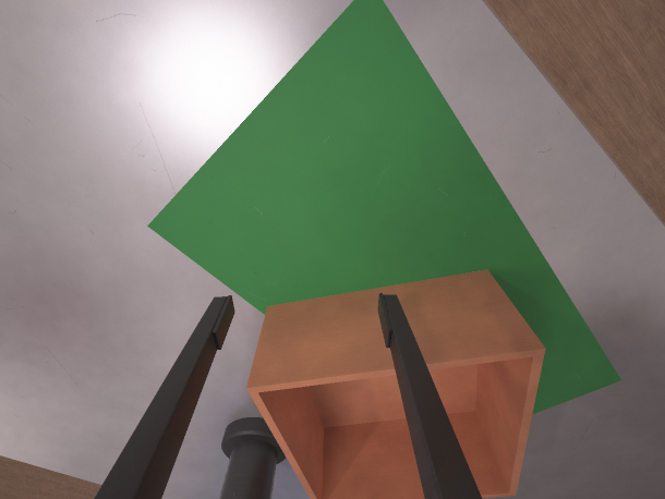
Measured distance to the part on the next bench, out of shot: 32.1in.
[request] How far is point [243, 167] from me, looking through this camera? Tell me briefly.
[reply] Point [243, 167] sits 9.2in from the camera.
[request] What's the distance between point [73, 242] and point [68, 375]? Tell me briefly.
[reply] Taking depth into account, point [73, 242] and point [68, 375] are 7.8in apart.
